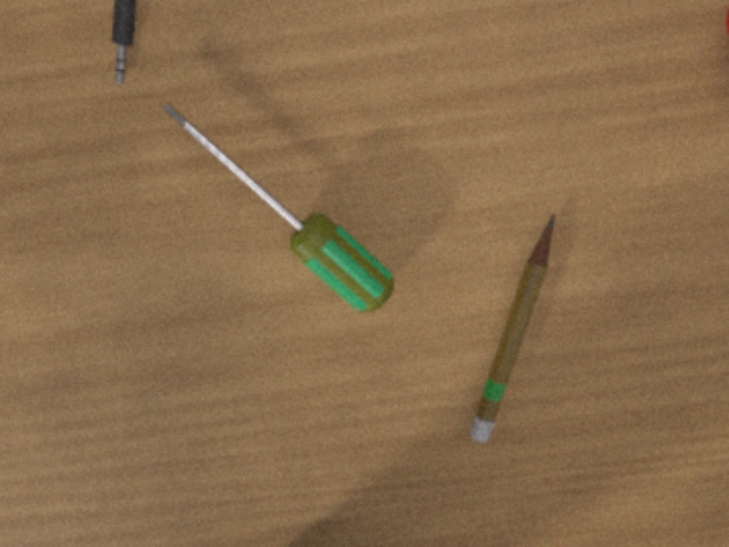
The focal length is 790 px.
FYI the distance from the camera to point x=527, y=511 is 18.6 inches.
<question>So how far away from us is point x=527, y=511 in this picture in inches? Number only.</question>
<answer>18.6</answer>
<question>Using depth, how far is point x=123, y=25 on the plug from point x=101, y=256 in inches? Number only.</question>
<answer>4.6</answer>
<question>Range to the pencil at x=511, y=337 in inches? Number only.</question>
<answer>16.6</answer>
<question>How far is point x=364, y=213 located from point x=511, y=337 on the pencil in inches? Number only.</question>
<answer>4</answer>
